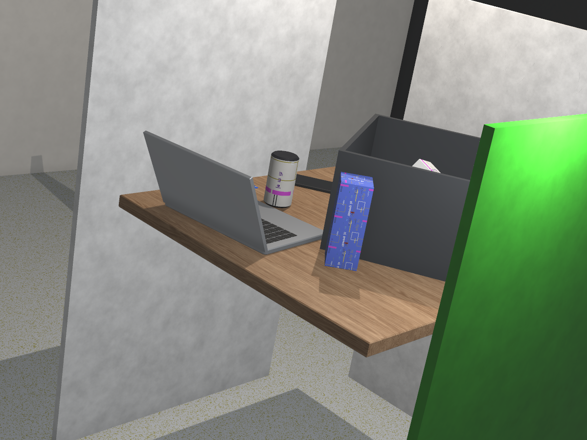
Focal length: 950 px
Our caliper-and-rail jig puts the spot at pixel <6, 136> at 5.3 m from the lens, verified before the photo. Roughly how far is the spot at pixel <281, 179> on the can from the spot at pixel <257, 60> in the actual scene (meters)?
The Euclidean distance from the spot at pixel <281, 179> on the can to the spot at pixel <257, 60> measures 0.54 m.
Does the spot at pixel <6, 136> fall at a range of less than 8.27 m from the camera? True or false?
True
